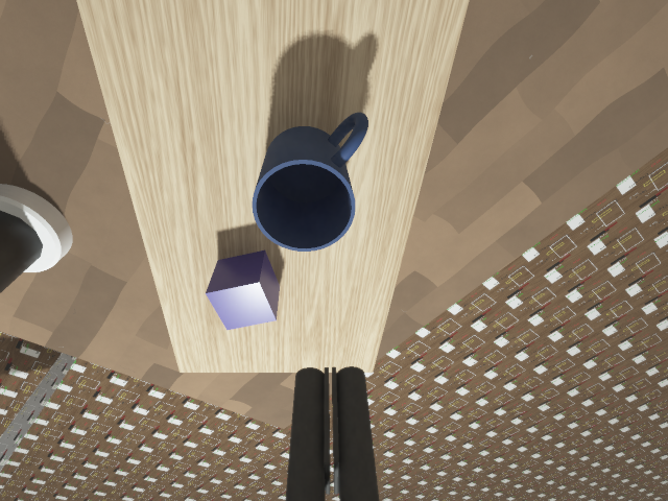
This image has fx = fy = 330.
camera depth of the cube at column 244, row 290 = 328 millimeters
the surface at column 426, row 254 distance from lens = 389 millimeters
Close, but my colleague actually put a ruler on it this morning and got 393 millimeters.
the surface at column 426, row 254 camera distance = 393 millimeters
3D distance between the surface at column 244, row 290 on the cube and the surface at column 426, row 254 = 210 millimeters
